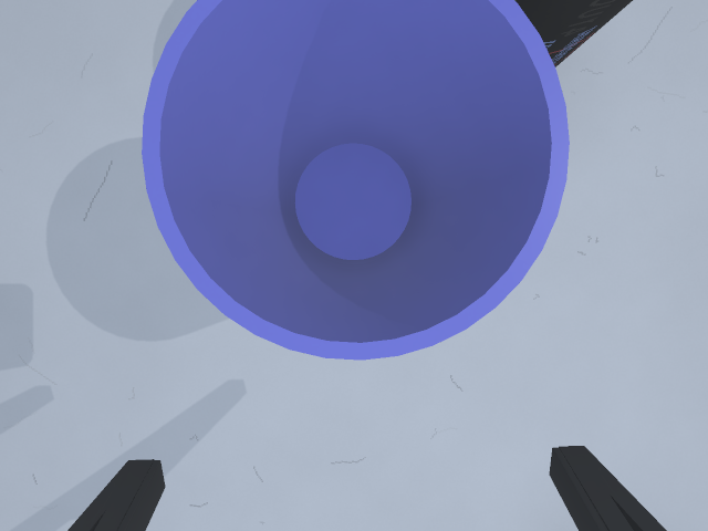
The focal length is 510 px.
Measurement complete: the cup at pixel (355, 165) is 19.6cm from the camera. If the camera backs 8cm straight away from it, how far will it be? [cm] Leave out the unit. 27.6
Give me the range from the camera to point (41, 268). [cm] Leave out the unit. 20.1
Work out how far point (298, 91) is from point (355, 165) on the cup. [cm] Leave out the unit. 6.3
